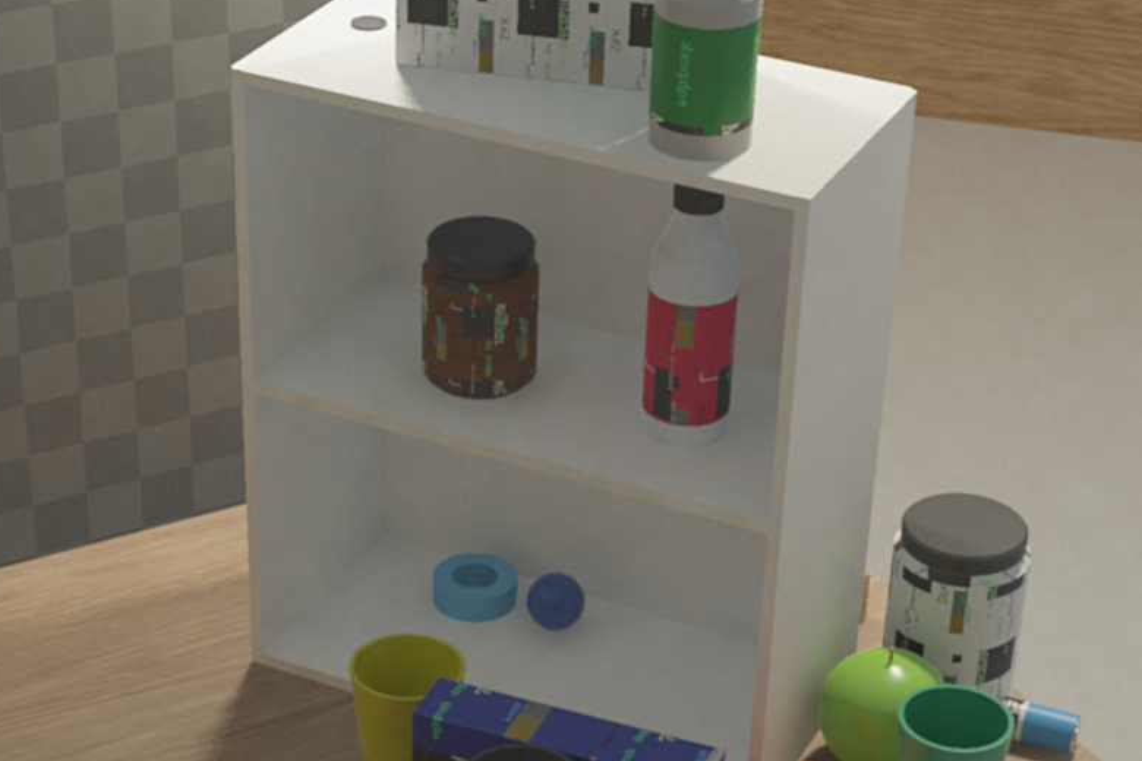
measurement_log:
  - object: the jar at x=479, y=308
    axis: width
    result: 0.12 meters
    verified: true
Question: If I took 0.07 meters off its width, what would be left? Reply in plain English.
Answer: That would be 0.05 meters.

